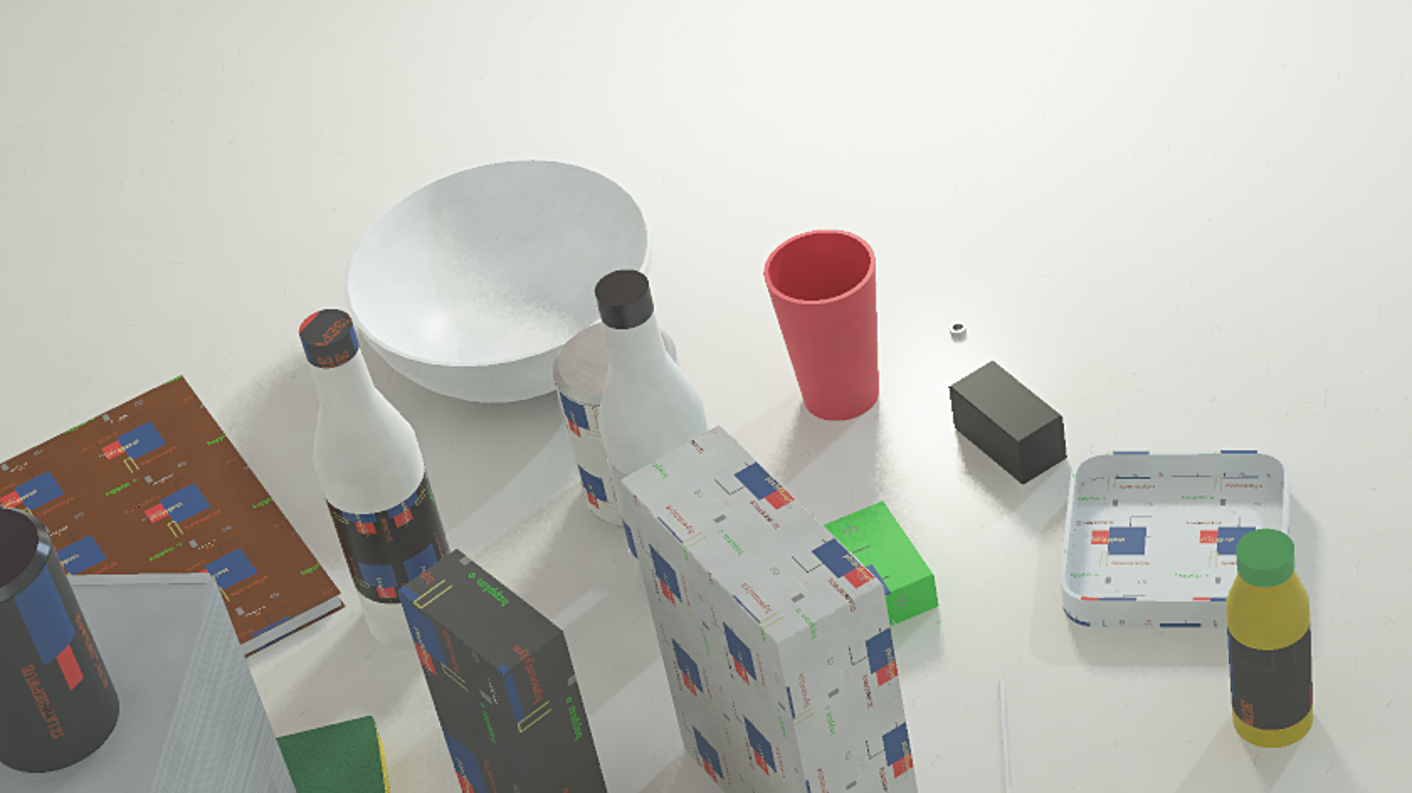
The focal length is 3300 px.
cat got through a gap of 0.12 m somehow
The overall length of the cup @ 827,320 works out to 0.12 m.
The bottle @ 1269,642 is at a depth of 1.74 m.
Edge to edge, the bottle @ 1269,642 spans 0.04 m.
